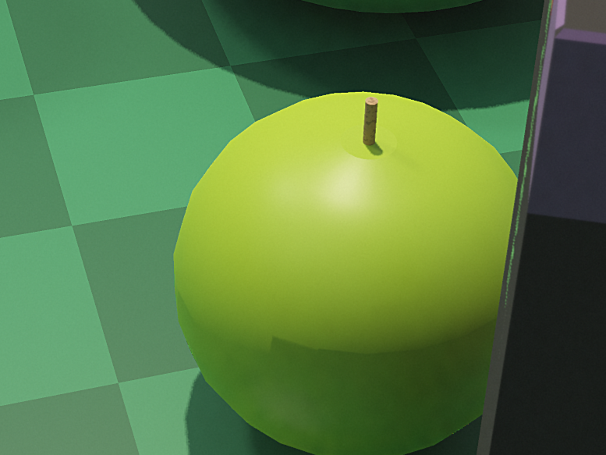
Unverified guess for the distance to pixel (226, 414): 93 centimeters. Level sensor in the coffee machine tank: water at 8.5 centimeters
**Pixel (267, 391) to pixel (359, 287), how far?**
About 3 centimeters.

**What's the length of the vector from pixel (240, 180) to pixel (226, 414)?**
About 6.5 centimeters.

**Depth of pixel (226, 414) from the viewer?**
About 37.8 centimeters.

